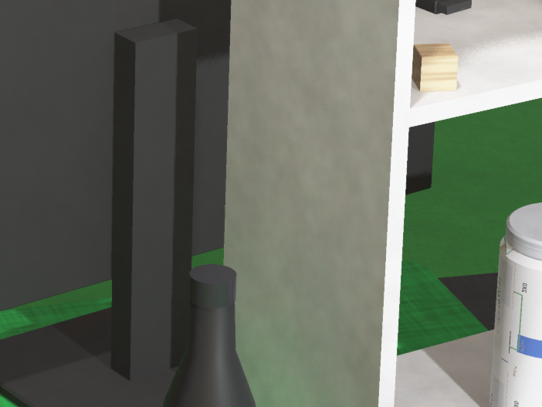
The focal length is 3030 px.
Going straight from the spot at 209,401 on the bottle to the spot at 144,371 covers 35 centimetres.
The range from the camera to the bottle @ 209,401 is 194 centimetres.
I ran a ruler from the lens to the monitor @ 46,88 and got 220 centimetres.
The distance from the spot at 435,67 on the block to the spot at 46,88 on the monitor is 32 centimetres.
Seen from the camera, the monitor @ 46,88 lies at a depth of 220 centimetres.
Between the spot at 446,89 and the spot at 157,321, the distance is 37 centimetres.
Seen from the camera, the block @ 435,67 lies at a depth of 203 centimetres.
